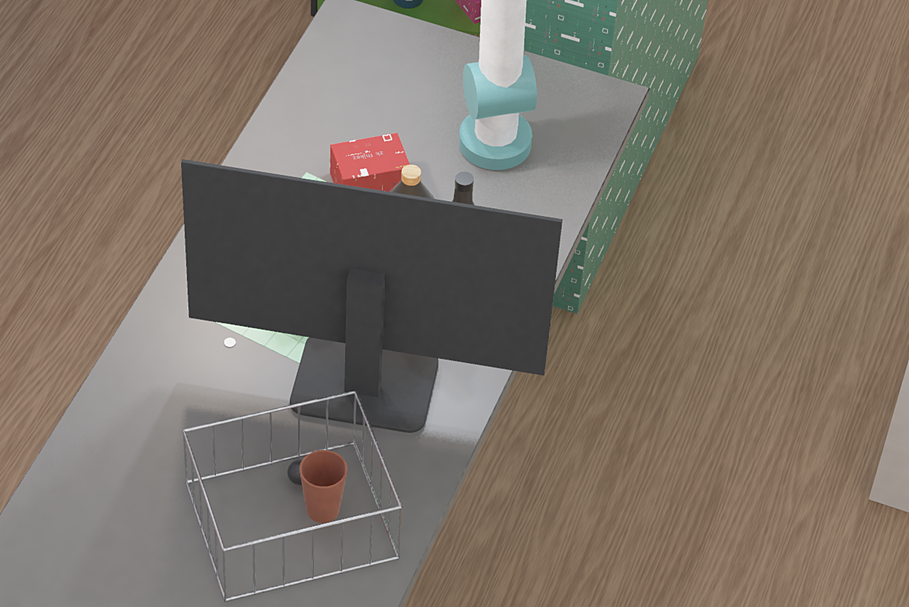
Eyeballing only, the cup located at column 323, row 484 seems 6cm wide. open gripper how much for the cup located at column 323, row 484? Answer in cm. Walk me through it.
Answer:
Depth ≈ 377.3 cm
Edges: (302, 486), (344, 486)
Size in the image = 344 − 302 = 42 px
Focal length ≈ 2500 px
True size = depth × size in the image ÷ focal length = 377.3 × 42 ÷ 2500 = 6.3 cm
